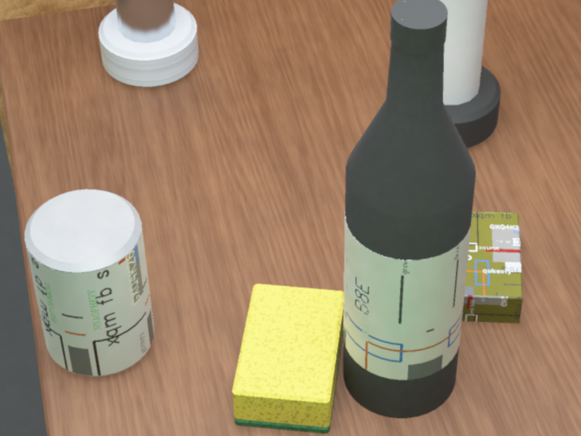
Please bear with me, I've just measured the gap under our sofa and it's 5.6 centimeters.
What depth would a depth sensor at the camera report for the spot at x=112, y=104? approx. 121.6 centimeters
